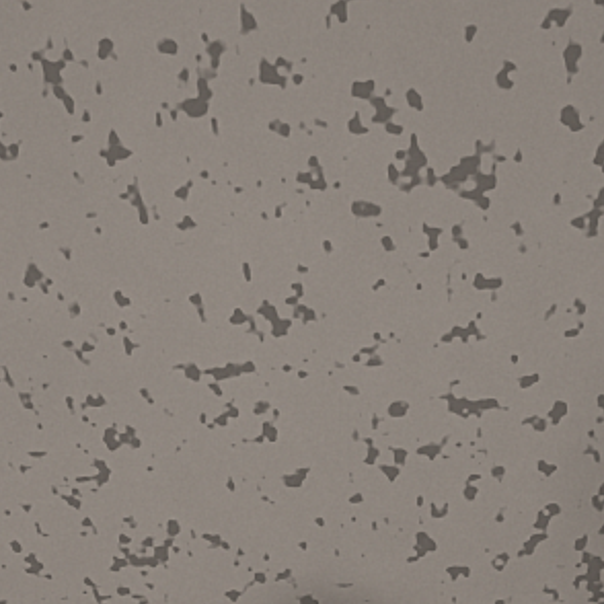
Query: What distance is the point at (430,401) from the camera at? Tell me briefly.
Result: Somewhere near 14 cm.
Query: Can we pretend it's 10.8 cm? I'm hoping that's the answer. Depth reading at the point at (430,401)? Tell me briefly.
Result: I'd estimate 14 cm.
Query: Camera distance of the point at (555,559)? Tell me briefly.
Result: 14.2 cm or so.
